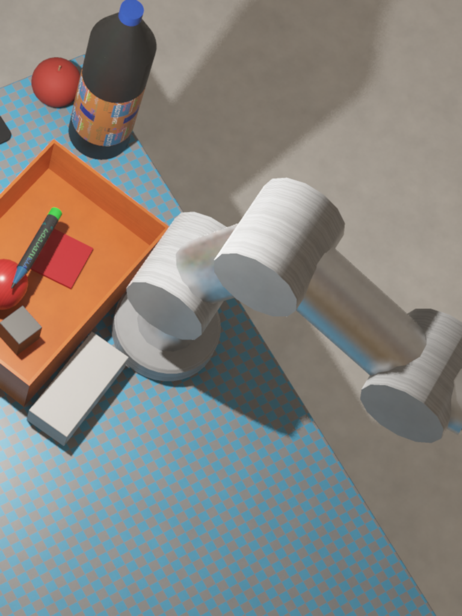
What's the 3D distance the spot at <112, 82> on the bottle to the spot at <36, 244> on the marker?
0.23 m.
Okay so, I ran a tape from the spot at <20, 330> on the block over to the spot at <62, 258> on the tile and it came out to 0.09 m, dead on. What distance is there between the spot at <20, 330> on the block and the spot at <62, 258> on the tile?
0.09 m.
